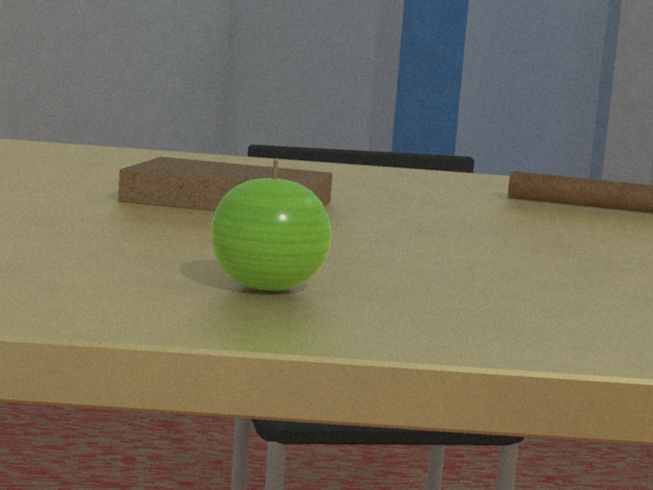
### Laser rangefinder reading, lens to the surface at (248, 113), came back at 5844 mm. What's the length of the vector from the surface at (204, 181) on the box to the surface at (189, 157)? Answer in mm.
434

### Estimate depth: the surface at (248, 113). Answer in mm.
5844

